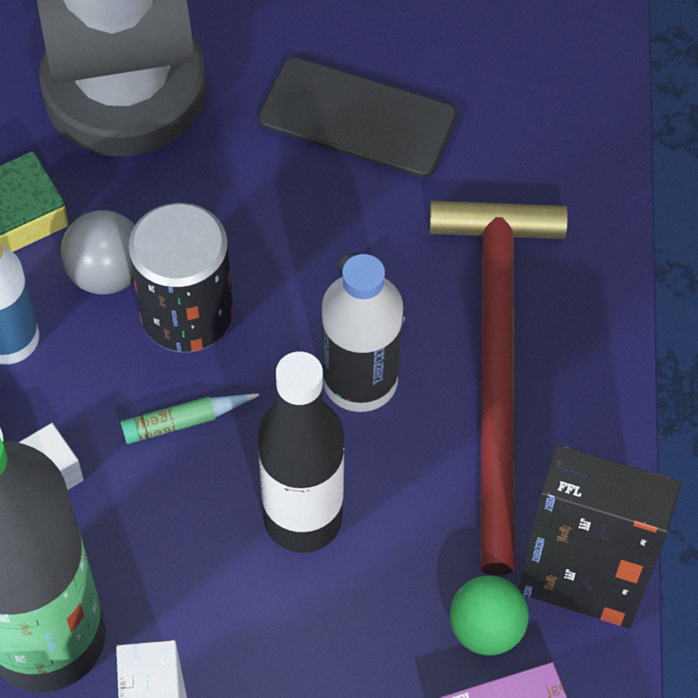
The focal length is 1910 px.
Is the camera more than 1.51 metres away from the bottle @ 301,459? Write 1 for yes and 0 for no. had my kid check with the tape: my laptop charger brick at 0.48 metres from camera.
0

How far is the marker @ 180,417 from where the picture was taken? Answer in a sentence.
Seen from the camera, the marker @ 180,417 lies at a depth of 1.47 metres.

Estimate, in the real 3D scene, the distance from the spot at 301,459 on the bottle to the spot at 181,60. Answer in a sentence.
The spot at 301,459 on the bottle and the spot at 181,60 are 0.4 metres apart.

